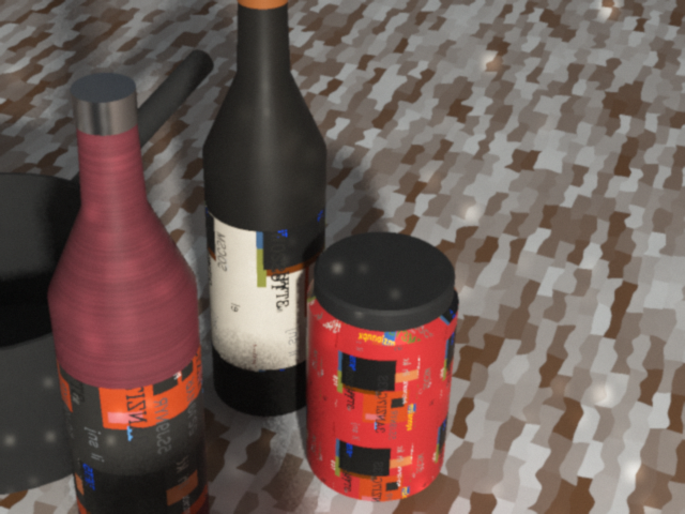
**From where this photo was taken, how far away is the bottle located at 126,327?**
607 millimeters.

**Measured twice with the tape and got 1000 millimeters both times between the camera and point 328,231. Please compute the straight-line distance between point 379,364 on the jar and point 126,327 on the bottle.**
157 millimeters.

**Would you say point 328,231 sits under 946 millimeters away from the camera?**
No.

